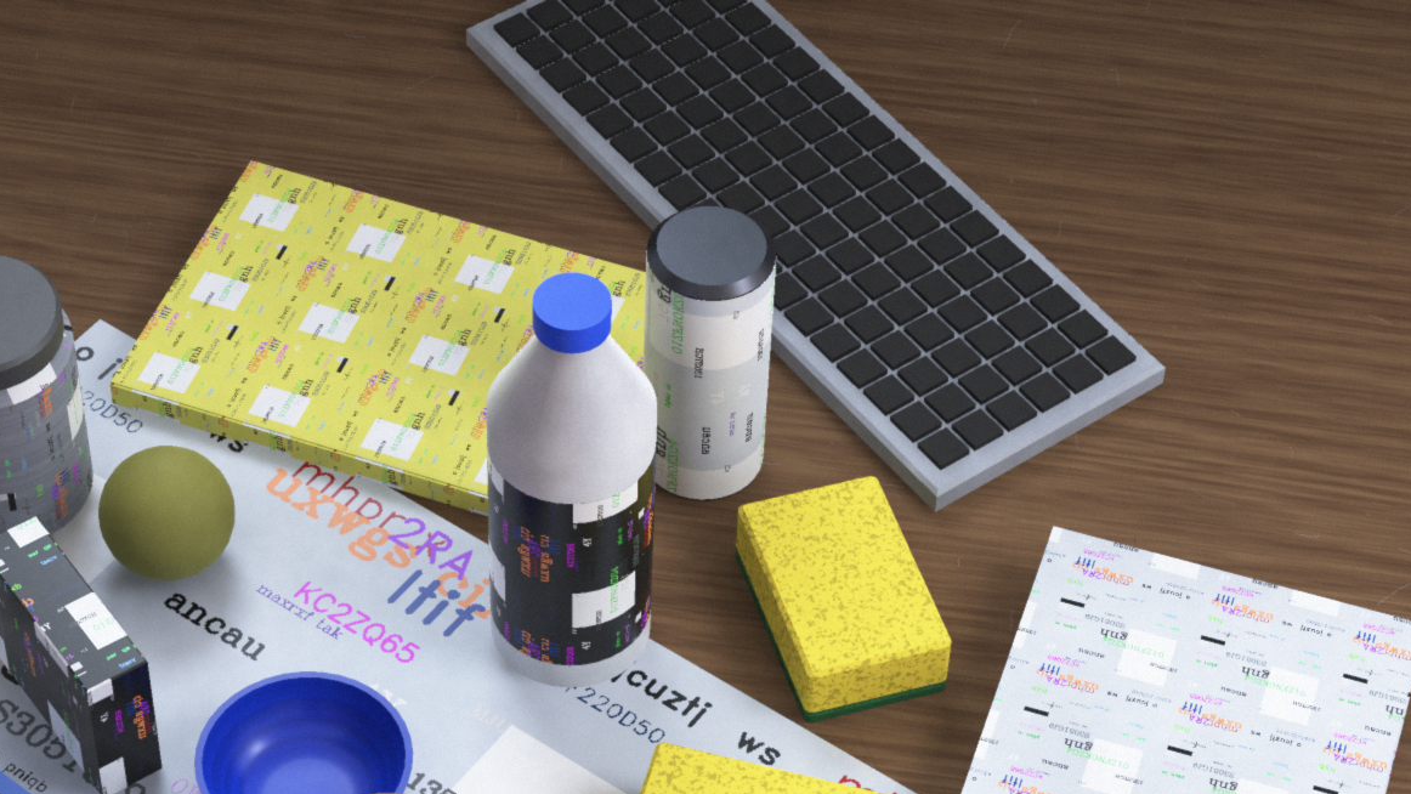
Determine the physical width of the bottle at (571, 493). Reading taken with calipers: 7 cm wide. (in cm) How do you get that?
Physical span ≈ 7.0 cm (as stated)
No estimate is needed, so the answer is 7.0 cm.
